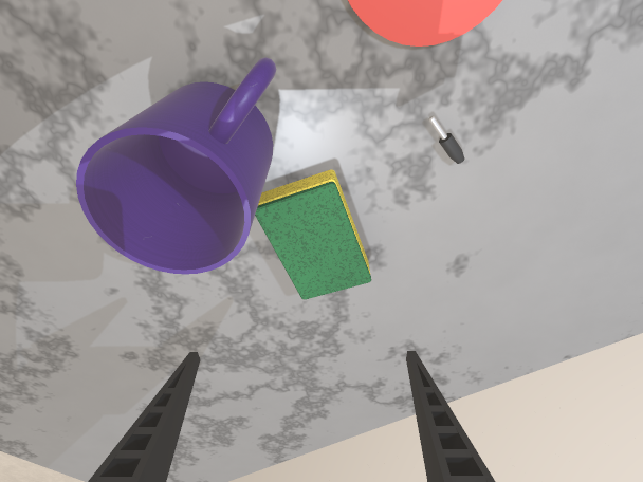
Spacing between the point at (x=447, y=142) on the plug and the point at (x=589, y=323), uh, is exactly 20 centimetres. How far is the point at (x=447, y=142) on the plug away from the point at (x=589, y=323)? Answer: 20 centimetres
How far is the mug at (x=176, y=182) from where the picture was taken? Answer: 18.4 centimetres
